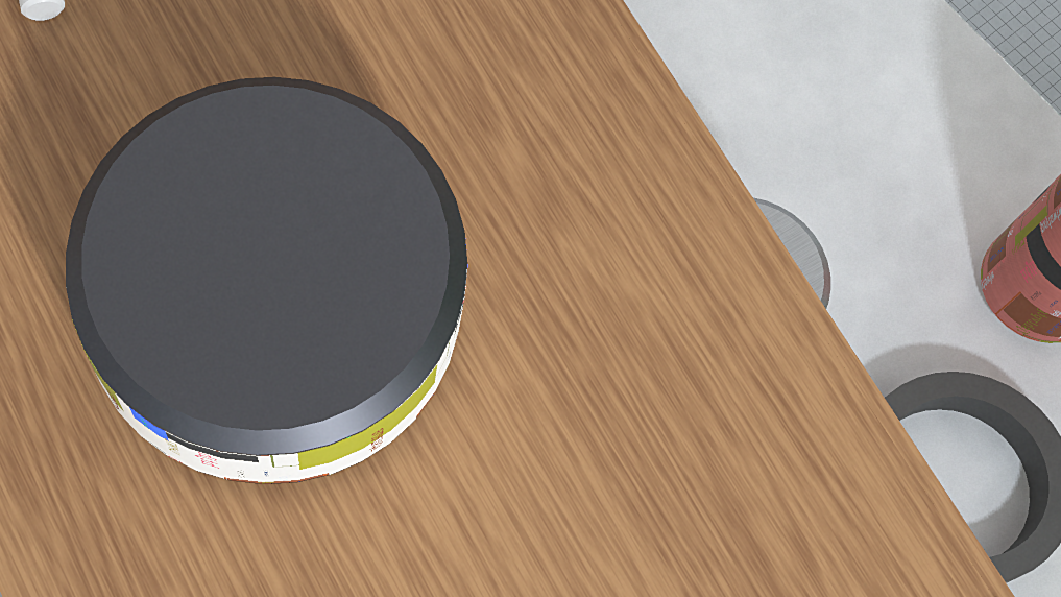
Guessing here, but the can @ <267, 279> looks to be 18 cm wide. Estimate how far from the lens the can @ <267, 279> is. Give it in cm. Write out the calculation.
Real size ≈ 8.3 cm
Edges: (66, 280), (465, 280)
Apparent size = 465 - 66 = 399 px
Focal length ≈ 1700 px
Distance = focal length · real size / apparent size = 1700 · 8.3 / 399 = 35.4 cm
